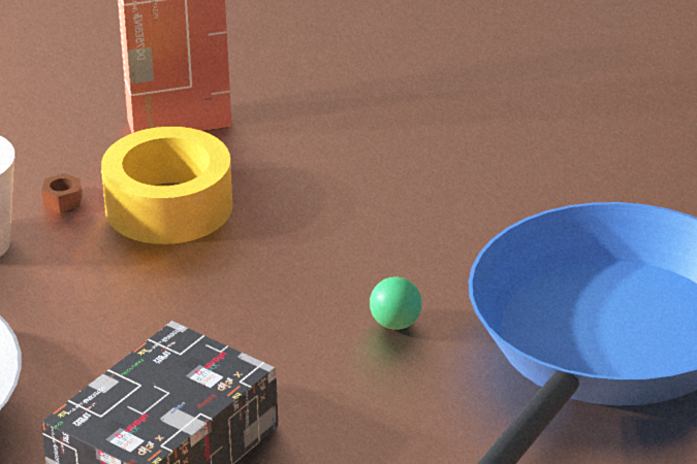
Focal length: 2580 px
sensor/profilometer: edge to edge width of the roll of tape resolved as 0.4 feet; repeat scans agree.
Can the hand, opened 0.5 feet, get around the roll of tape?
Yep.

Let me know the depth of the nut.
8.3 feet.

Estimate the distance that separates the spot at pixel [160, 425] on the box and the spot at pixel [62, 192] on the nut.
1.4 feet.

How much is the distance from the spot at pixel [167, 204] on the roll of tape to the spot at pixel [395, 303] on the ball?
0.9 feet.

